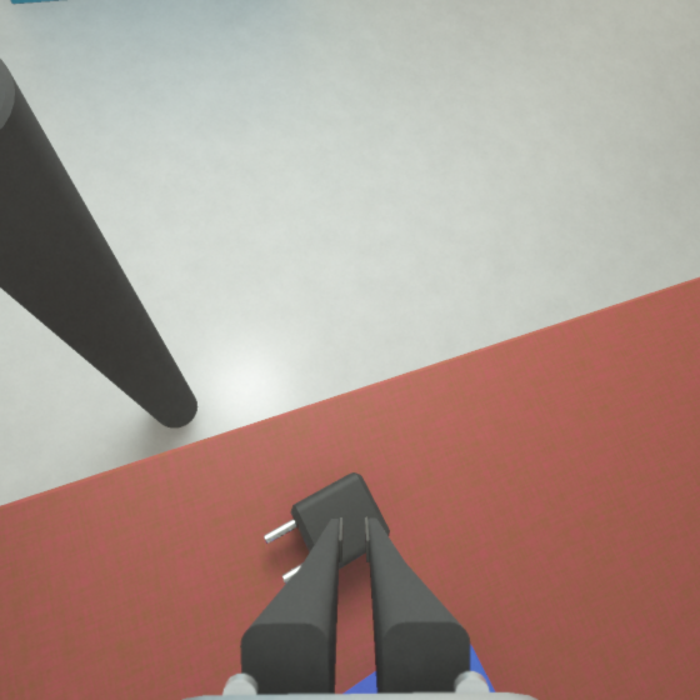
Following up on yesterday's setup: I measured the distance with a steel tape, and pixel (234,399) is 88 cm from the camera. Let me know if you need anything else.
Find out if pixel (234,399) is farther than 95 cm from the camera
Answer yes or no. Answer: No
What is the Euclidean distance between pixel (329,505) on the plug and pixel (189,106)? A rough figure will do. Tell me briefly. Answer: A straight line from pixel (329,505) on the plug to pixel (189,106) would be 112 cm long.
